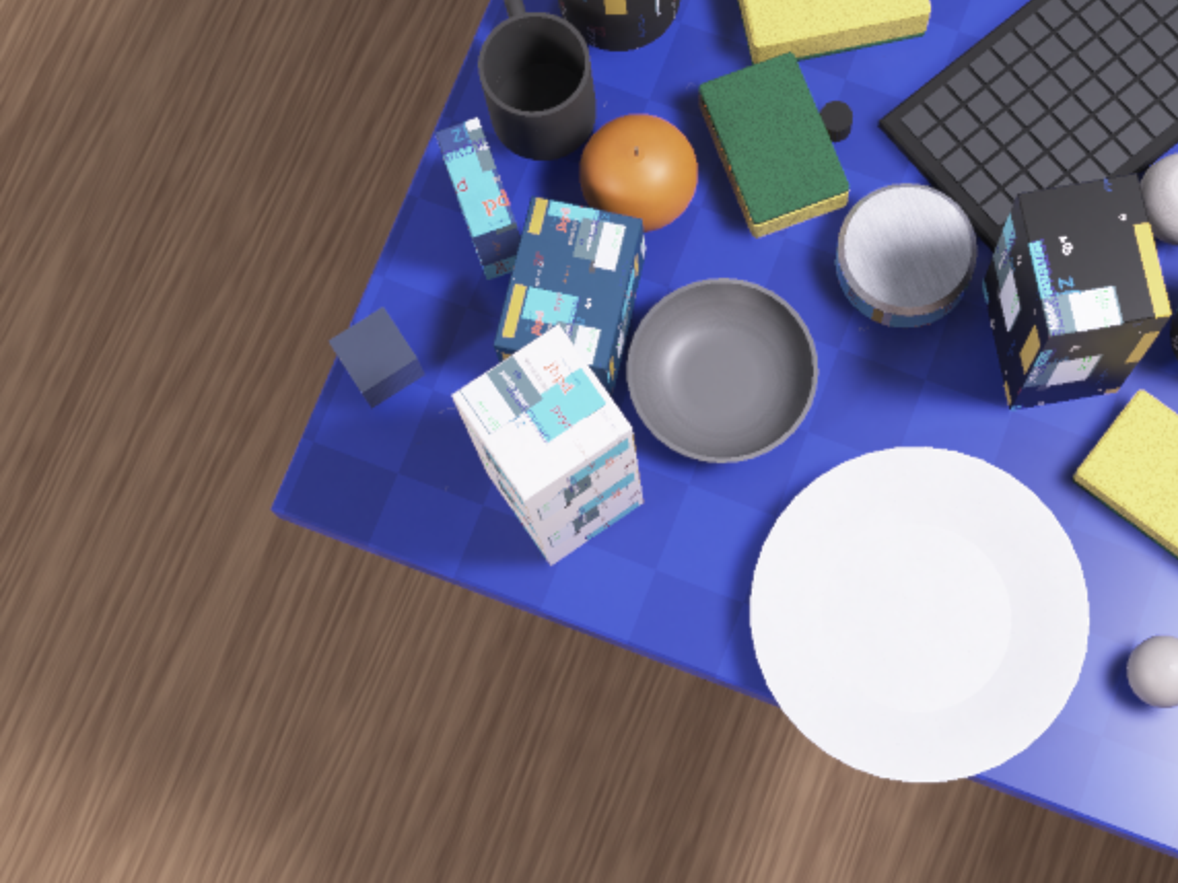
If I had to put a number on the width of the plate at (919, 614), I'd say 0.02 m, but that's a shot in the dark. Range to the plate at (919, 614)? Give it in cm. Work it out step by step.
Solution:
Real size ~ 19.7 cm
Endpoints: (769, 539), (1071, 690)
Apparent size = sqrt((1071 - 769)**2 + (690 - 539)**2) = 338 px
Focal length ~ 2240 px
Distance = focal length * real size / apparent size = 2240 * 19.7 / 338 = 130.6 cm
